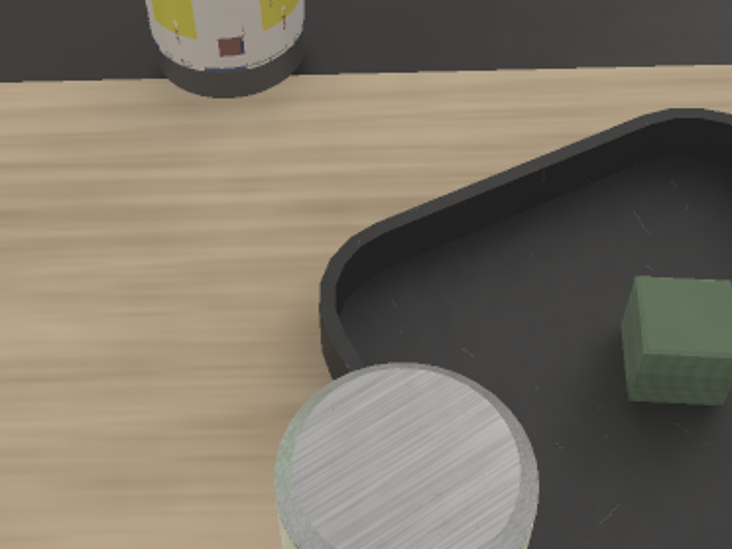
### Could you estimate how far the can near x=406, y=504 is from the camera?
0.219 m or so.

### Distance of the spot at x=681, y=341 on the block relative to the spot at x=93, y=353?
Approximately 0.202 m.

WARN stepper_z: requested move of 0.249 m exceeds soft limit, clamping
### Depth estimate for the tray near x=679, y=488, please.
Depth: 0.365 m.

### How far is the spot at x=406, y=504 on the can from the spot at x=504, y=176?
Roughly 0.22 m.

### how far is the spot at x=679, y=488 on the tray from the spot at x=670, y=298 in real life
About 0.061 m.

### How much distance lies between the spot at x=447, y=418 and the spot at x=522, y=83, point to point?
Estimated: 0.281 m.

